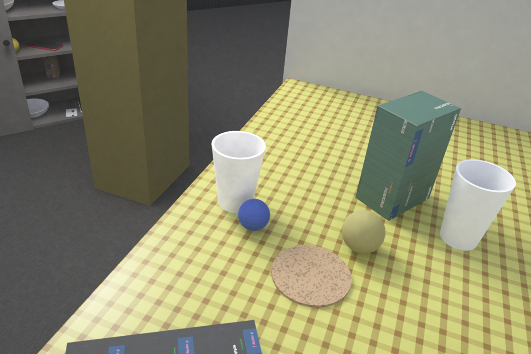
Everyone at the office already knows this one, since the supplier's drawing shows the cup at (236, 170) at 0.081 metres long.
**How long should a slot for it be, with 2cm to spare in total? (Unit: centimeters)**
10.1cm

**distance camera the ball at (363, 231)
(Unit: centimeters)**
47.2cm

